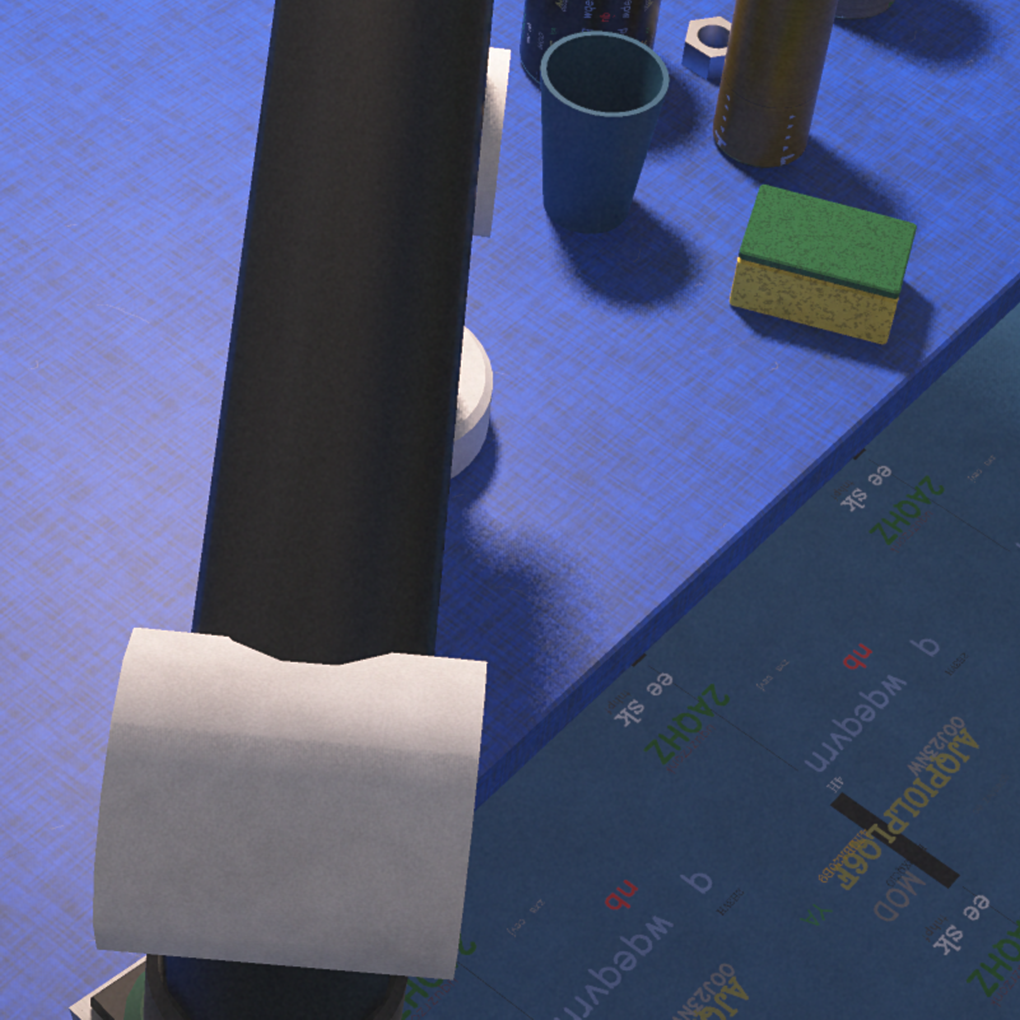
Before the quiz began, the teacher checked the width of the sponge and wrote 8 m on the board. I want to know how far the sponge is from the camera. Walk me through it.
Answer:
8 m can't be right, so I'll go by the picture.
Physical size: about 8.5 cm
Edge pixels: (742, 243), (902, 285)
Size in pixels = sqrt((902 - 742)^2 + (285 - 243)^2) = 165 px
Focal length: about 2840 px
Distance = focal length * physical size / size in pixels = 2840 * 8.5 / 165 = 146.3 cm
